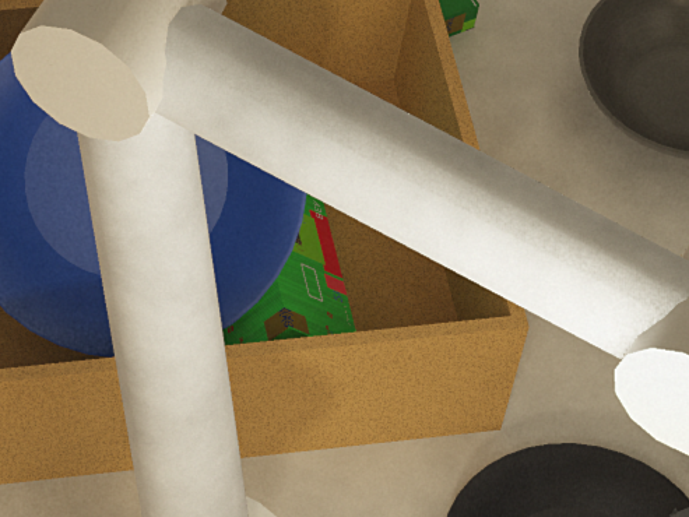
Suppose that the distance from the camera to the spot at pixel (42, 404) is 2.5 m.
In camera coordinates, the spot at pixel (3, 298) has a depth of 2.5 m.
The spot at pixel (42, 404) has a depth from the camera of 2.5 m.
